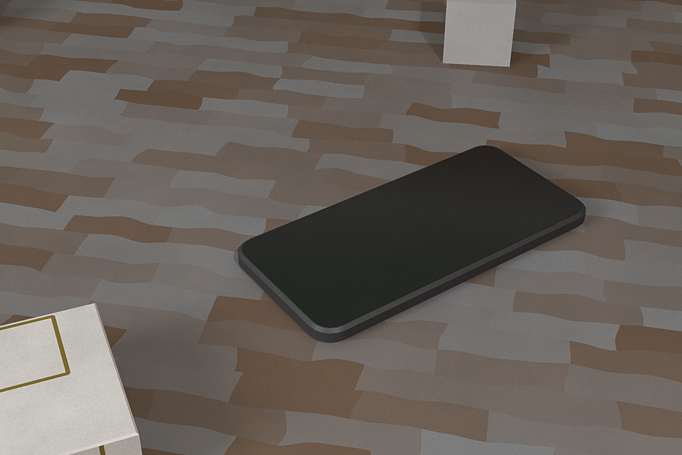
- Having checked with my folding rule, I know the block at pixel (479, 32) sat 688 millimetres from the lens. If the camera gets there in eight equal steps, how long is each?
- Going by the figure you gave, it's 86 millimetres.
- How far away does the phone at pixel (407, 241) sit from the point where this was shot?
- That's 531 millimetres.
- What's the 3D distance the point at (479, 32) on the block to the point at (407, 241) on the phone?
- I get 215 millimetres.
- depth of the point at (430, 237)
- That's 533 millimetres.
